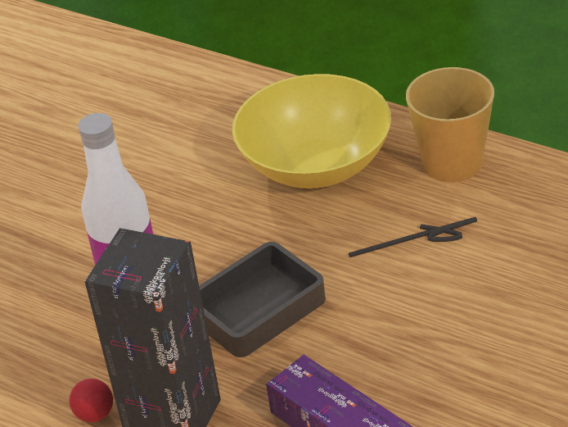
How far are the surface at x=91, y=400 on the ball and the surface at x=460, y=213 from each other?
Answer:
Approx. 0.43 meters.
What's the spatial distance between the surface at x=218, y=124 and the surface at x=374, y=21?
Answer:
Approx. 1.3 meters.
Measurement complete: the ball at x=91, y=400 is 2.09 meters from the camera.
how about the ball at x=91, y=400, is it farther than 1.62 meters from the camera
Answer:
Yep.
